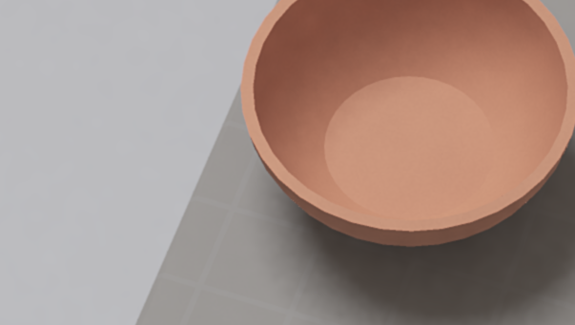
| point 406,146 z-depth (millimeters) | 834 |
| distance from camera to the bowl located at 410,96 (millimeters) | 842 |
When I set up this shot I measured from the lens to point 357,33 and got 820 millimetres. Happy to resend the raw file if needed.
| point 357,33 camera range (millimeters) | 820 |
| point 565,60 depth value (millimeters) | 793 |
